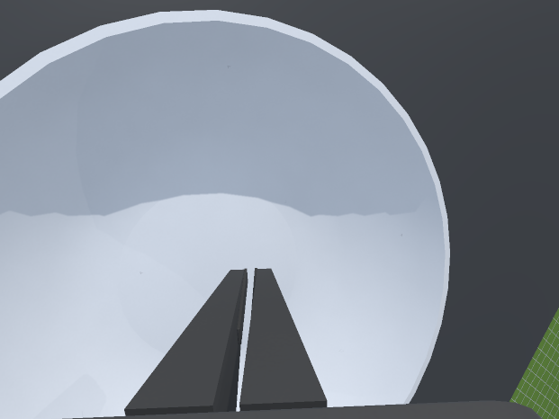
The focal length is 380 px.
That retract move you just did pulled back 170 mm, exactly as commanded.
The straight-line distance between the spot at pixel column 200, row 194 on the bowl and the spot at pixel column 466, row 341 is 205 mm.
